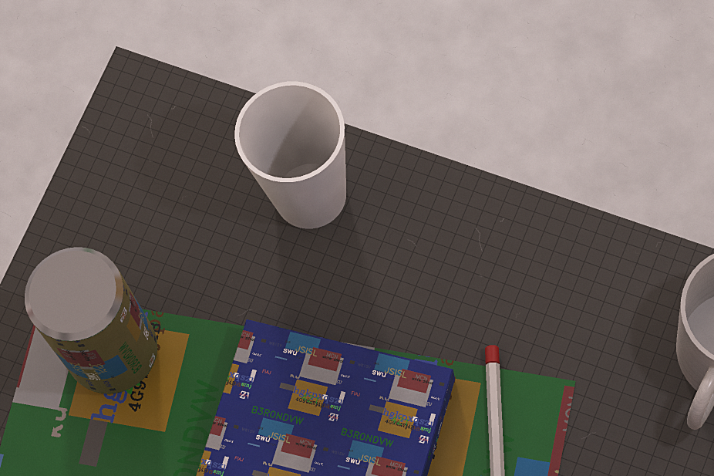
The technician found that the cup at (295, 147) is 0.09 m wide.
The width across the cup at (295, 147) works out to 0.09 m.
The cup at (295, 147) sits 1.88 m from the camera.
